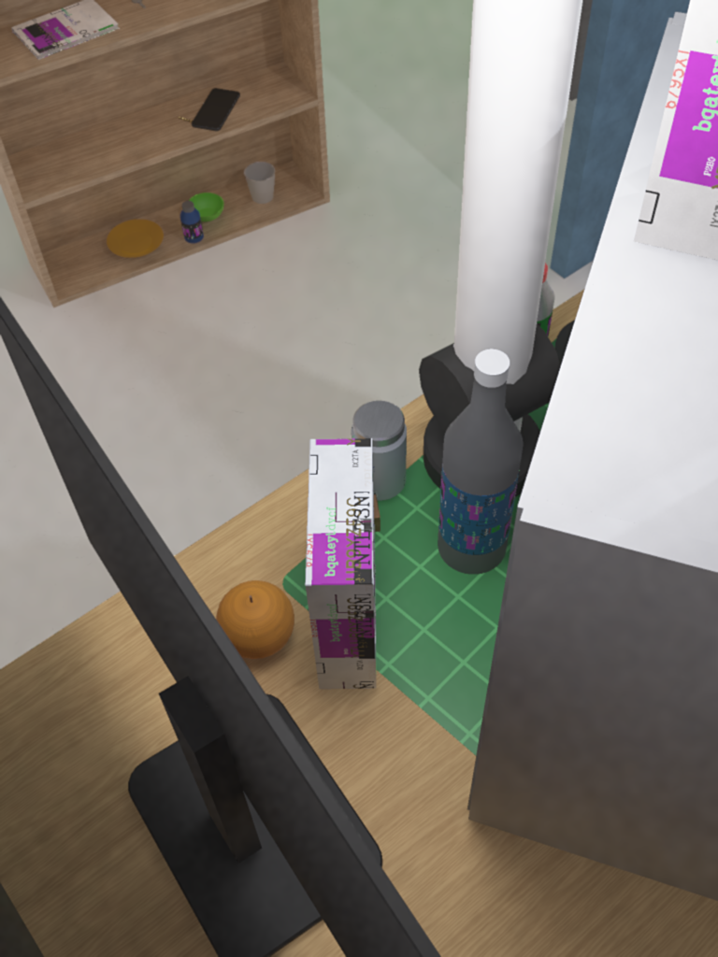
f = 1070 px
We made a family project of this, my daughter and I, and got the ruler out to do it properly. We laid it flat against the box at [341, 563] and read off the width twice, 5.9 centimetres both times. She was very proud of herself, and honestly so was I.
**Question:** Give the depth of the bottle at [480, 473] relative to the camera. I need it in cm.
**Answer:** About 100.8 cm.

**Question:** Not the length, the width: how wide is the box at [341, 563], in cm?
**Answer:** 5.9 cm.

